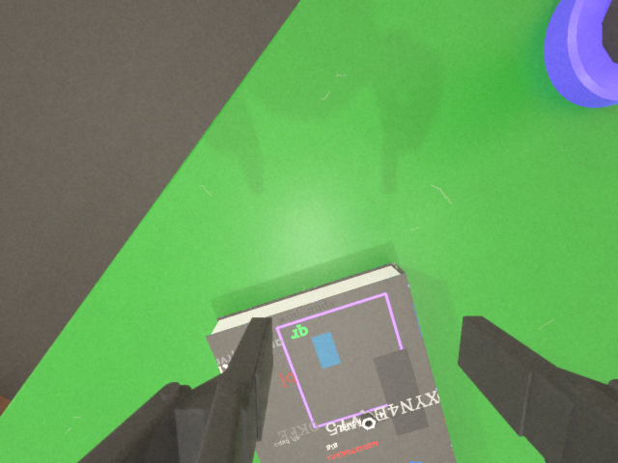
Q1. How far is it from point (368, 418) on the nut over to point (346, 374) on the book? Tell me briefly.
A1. Straight line: 38 millimetres.

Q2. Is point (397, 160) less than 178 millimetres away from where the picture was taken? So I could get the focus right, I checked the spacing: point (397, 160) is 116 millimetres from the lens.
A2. Yes

